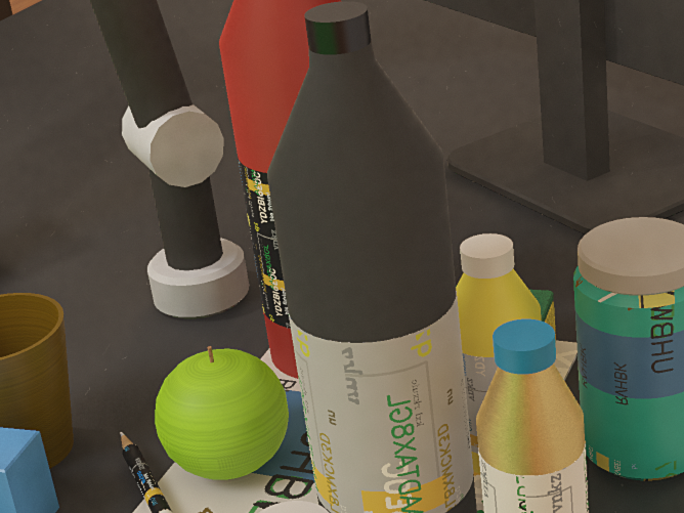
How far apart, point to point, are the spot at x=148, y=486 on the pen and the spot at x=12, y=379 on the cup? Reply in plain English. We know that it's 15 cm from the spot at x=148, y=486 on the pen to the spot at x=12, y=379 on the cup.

The vector from the spot at x=148, y=486 on the pen to the spot at x=12, y=379 on the cup has a length of 15 cm.

